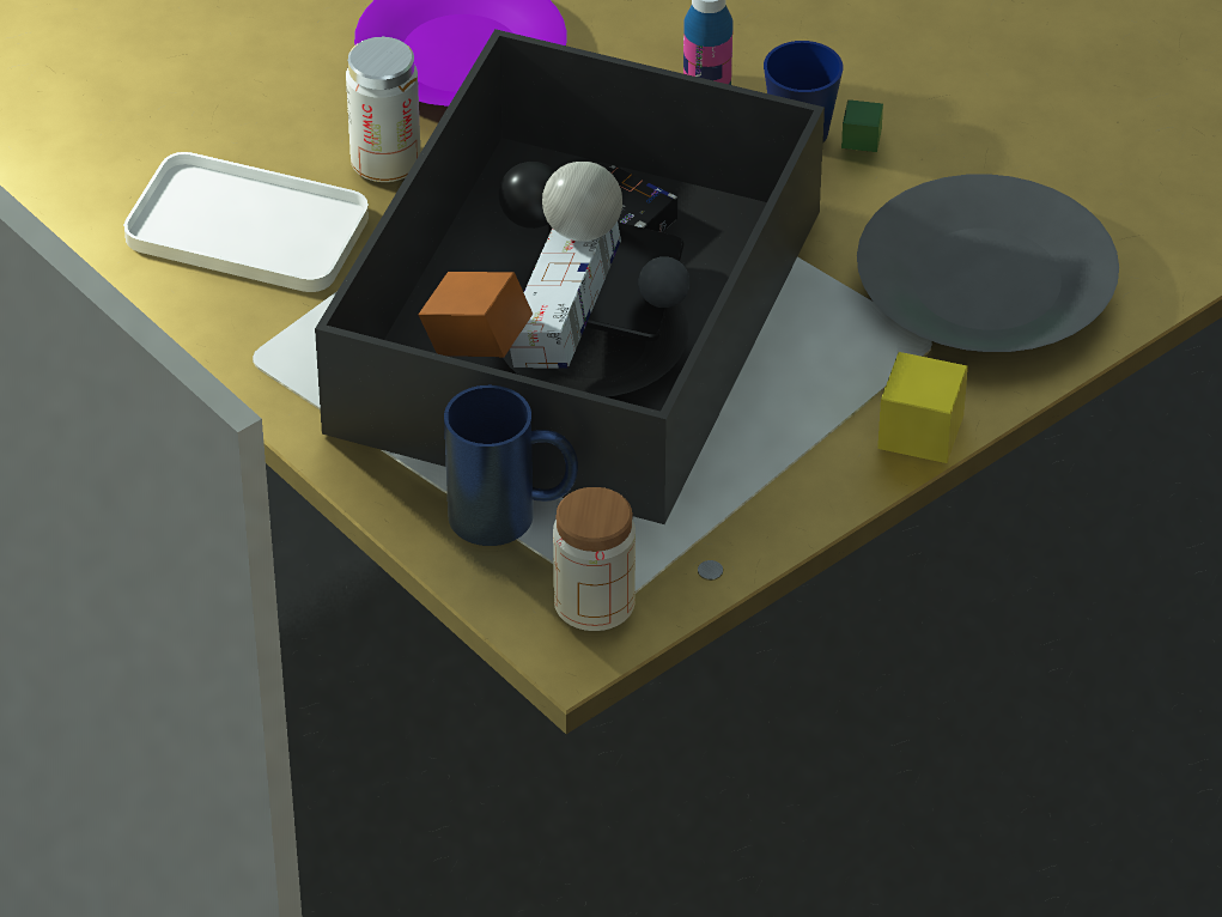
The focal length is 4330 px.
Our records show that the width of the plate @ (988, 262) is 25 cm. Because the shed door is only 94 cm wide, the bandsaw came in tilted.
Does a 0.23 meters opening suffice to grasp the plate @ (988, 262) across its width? No.
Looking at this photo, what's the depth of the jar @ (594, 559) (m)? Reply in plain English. In camera coordinates, the jar @ (594, 559) has a depth of 3.76 meters.
